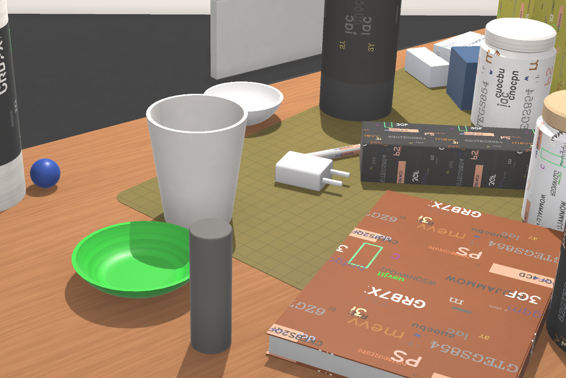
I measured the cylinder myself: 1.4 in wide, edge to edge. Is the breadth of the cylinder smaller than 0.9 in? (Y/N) N
